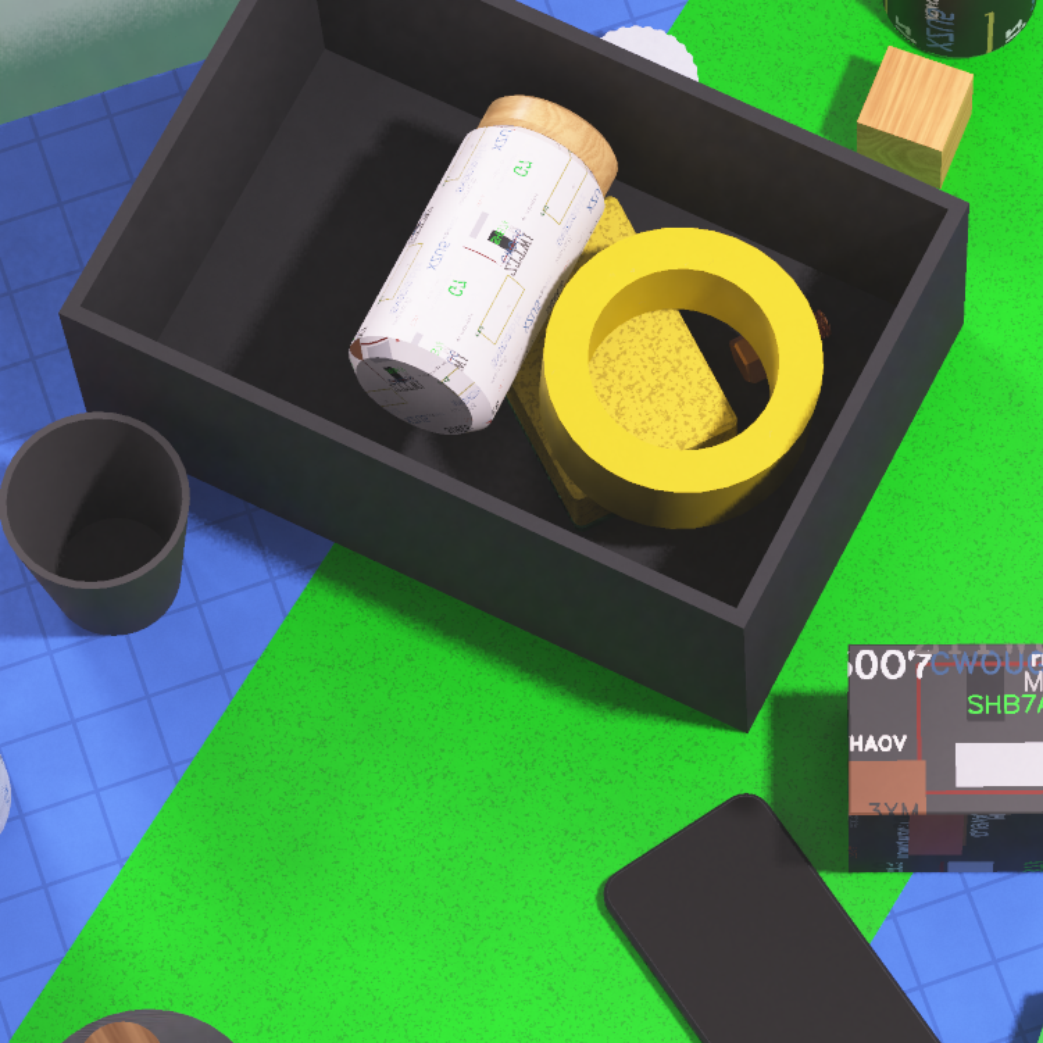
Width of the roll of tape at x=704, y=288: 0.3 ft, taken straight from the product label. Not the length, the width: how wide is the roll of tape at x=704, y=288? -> 0.3 ft
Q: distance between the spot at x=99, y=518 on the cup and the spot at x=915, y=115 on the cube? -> 1 ft
